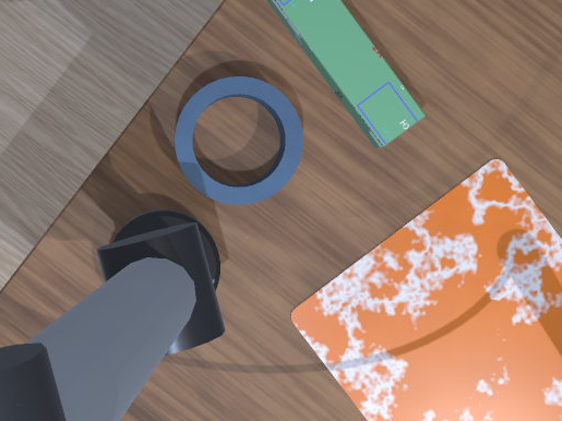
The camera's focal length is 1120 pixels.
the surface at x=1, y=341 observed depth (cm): 94.9
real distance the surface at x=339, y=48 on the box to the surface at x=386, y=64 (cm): 4.1
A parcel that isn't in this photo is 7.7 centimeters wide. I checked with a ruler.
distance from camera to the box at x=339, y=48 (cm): 92.3
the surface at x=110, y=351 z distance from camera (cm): 49.8
